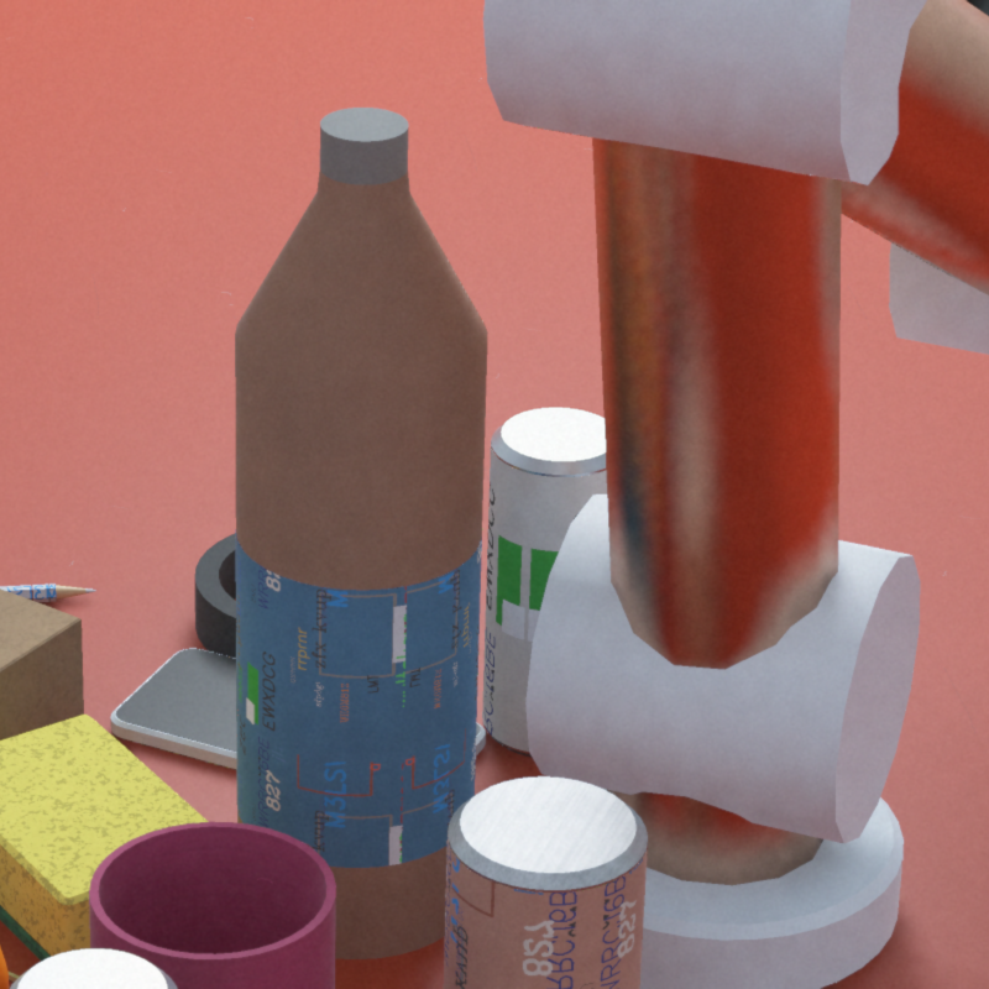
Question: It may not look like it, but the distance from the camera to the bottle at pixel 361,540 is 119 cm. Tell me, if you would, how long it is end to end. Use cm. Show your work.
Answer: Depth ~ 119.0 cm (as stated)
Edges: (361, 108), (361, 958)
Span in the image = 958 - 108 = 850 px
Focal length ~ 3850 px
Actual span = depth * span in the image / focal length = 119.0 * 850 / 3850 = 26.3 cm
